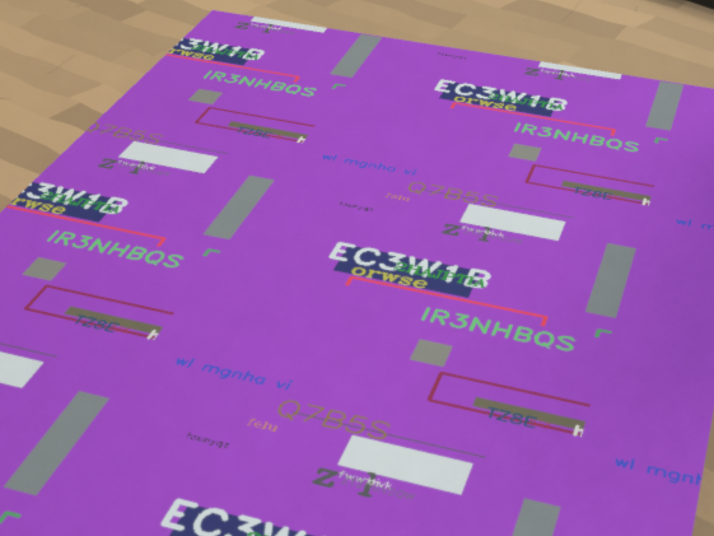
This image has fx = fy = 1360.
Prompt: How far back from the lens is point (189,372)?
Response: 24.1 centimeters

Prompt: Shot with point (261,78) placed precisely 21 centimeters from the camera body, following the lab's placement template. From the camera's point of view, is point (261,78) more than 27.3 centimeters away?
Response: no

